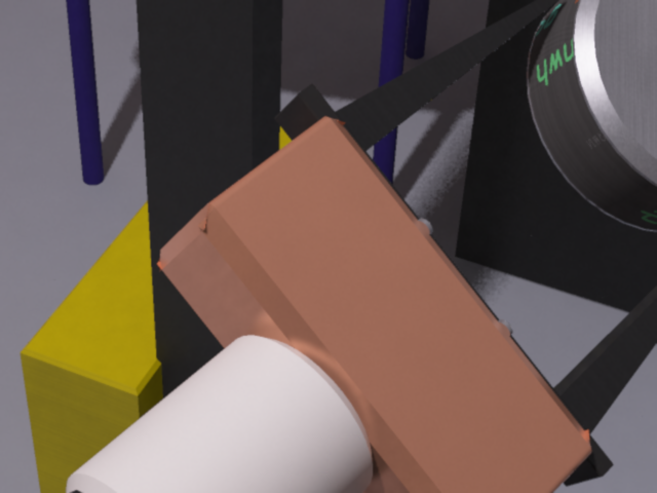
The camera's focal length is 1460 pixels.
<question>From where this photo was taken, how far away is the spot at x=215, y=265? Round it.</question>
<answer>36 centimetres</answer>
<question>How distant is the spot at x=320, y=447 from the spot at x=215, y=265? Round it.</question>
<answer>5 centimetres</answer>
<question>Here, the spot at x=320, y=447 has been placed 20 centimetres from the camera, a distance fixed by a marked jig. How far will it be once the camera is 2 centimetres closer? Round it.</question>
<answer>18 centimetres</answer>
